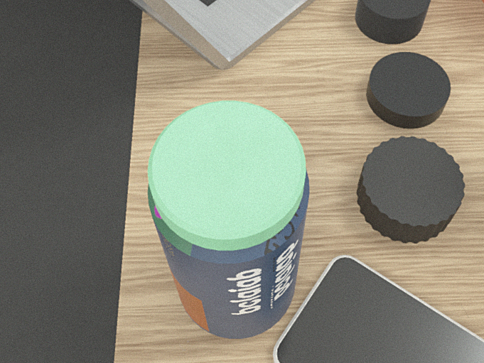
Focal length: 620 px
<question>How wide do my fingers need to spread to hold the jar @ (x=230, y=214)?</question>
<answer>about 62mm</answer>
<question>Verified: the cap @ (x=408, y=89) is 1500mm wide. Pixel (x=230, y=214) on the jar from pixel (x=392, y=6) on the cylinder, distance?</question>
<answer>about 265mm</answer>
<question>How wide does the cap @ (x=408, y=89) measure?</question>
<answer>It looks closer to 53mm, so I'd double-check that 1500mm.</answer>
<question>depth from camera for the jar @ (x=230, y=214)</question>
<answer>about 234mm</answer>
